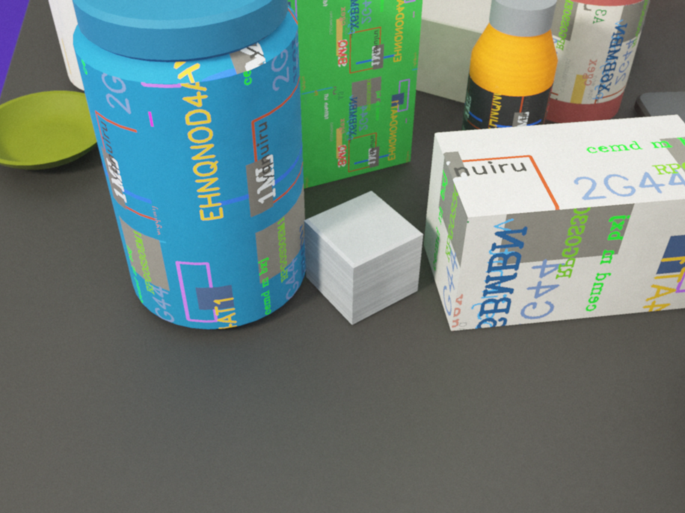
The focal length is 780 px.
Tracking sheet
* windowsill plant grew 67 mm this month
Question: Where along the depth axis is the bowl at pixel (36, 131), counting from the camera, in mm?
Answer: 458 mm

